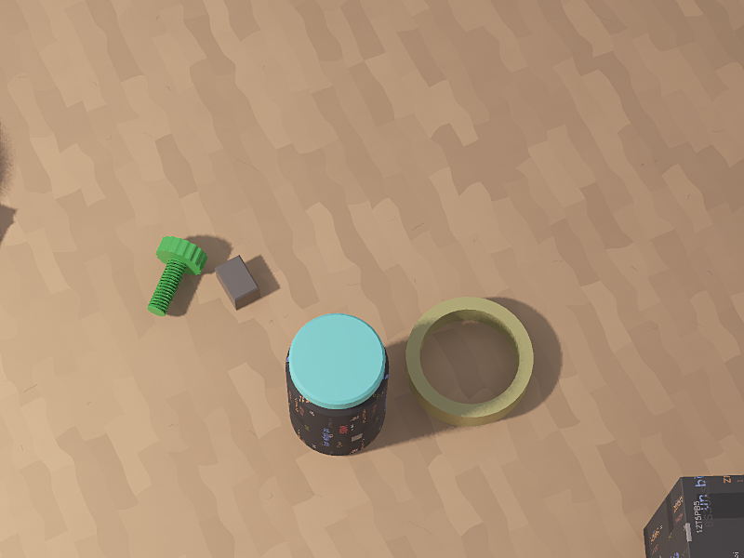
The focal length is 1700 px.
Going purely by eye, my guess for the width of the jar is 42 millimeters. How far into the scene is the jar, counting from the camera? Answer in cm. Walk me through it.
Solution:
Physical size ≈ 7.0 cm
Edges: (286, 384), (387, 384)
Apparent size = 387 − 286 = 101 px
Distance from the camera = focal length × physical size / apparent size = 1700 × 7.0 / 101 = 117.8 cm
